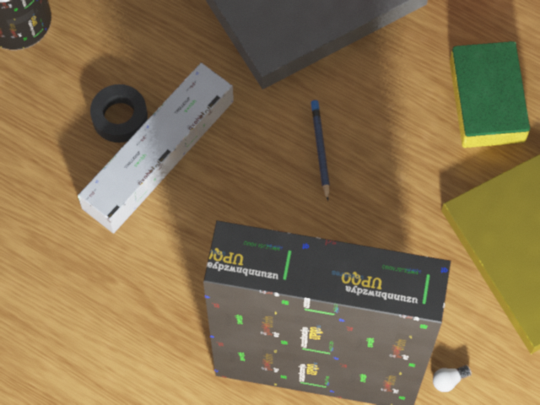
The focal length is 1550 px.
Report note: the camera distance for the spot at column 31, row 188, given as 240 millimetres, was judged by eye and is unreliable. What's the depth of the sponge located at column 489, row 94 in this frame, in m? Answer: The depth is 1.55 m.
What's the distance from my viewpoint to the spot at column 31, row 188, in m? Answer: The depth is 1.55 m.
